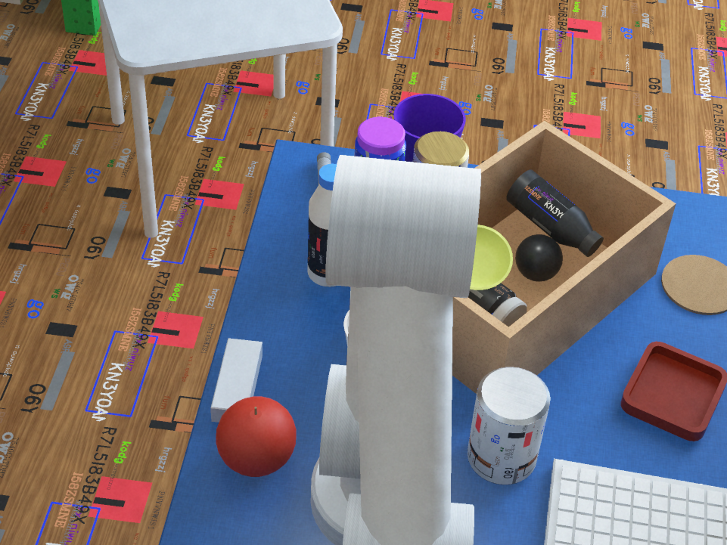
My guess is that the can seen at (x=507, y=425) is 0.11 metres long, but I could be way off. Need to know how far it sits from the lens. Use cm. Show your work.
Actual size ≈ 12.6 cm
Opposite edges: (494, 483), (519, 368)
Size in the image = √((519 − 494)² + (483 − 368)²) = 118 px
Focal length ≈ 1310 px
Distance = focal length × actual size ÷ size in the image = 1310 × 12.6 ÷ 118 = 139.9 cm
